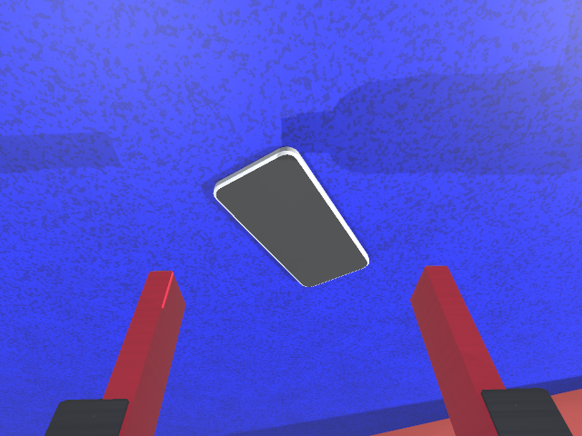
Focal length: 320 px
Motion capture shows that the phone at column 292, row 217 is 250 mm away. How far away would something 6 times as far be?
1500 mm
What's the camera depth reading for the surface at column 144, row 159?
~220 mm
